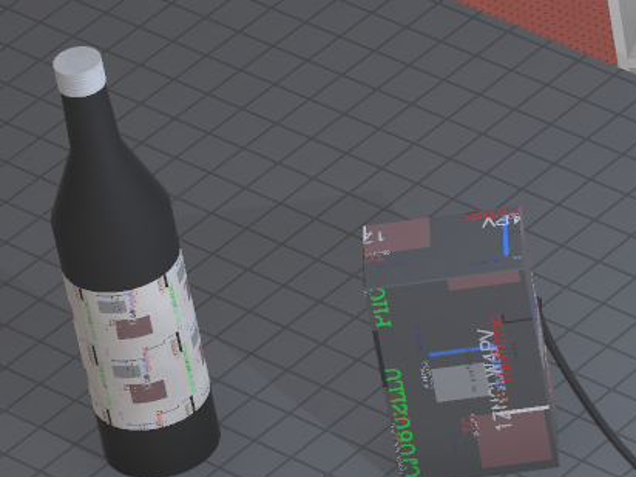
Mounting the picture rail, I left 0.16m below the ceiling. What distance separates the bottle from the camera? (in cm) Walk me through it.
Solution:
True span ≈ 7.4 cm
Edge pixels: (64, 275), (180, 248)
Span in pixels = √((180 − 64)² + (275 − 248)²) = 119 px
Focal length ≈ 7190 px
Depth = focal length × true span ÷ span in pixels = 7190 × 7.4 ÷ 119 = 447.1 cm
